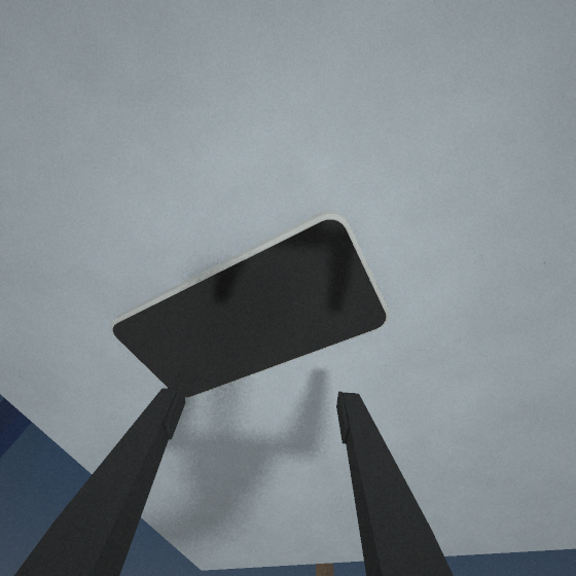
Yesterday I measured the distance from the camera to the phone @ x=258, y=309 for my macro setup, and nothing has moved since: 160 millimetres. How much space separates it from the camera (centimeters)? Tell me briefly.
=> According to the information above, 16 cm.
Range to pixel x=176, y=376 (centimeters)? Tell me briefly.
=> Depth: 19 cm.
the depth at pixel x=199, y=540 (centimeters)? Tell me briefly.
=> 33 cm from the camera.
